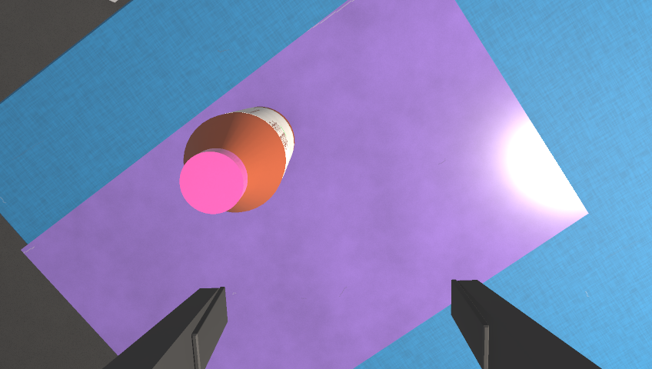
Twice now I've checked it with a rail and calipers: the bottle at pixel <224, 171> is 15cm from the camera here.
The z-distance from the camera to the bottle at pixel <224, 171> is 15cm.
